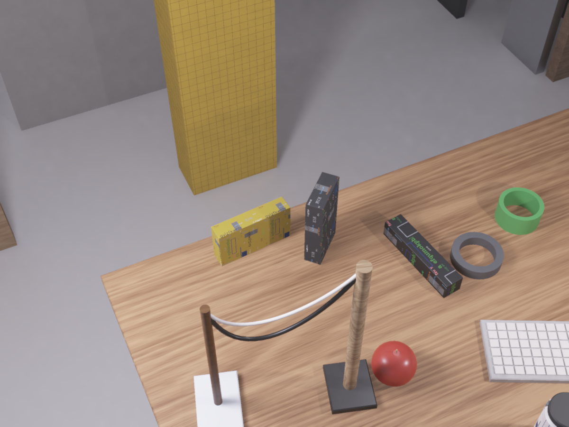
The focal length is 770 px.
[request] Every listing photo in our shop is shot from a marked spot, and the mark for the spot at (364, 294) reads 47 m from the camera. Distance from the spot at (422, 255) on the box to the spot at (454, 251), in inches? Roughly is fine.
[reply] 3 in
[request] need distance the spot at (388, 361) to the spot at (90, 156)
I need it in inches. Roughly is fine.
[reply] 82 in
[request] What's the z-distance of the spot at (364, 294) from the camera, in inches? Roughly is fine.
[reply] 47 m can't be right. It looks like about 47 in.
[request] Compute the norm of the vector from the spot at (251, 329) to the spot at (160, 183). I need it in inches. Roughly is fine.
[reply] 65 in
